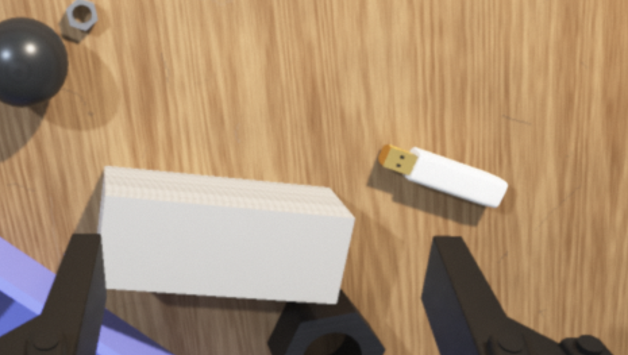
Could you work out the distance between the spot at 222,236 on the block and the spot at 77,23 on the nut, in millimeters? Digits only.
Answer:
89
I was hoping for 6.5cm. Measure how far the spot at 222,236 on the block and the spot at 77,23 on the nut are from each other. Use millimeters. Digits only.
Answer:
89
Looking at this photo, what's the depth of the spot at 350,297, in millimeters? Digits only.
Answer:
319
